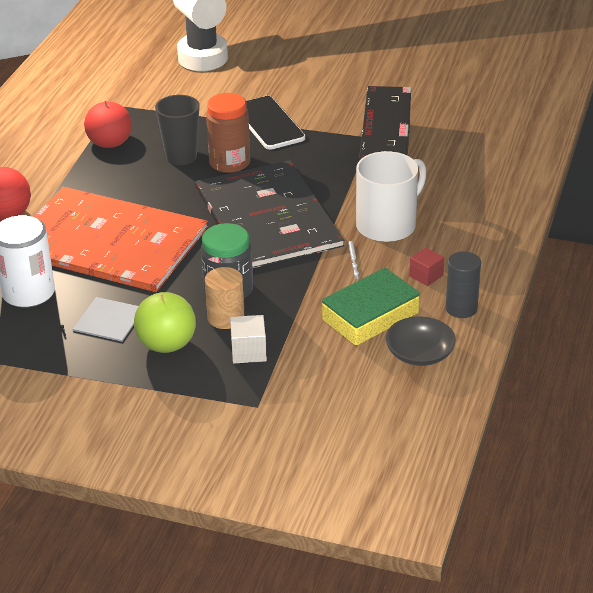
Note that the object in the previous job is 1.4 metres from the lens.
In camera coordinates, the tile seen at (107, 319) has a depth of 2 metres.
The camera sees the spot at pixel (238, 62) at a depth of 2.6 metres.
